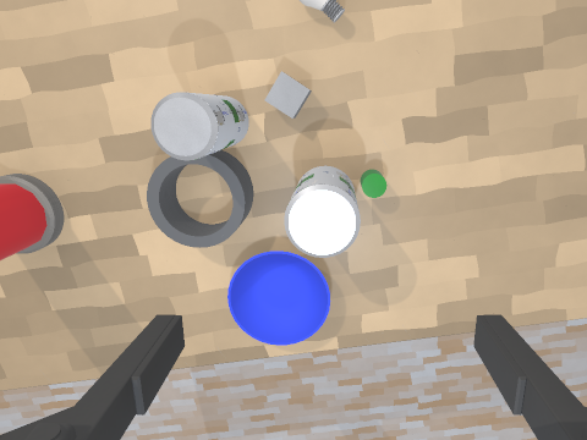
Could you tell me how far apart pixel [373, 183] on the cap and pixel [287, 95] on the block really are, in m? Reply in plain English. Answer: Roughly 0.12m.
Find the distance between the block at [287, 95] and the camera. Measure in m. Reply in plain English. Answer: Around 0.42m.
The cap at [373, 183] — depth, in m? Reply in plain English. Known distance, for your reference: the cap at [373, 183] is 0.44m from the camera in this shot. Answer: 0.44m from the camera.
